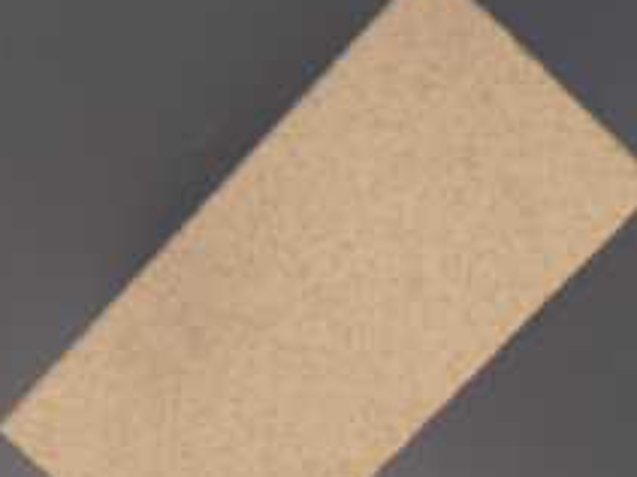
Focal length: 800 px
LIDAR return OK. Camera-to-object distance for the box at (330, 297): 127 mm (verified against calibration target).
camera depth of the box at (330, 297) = 127 mm
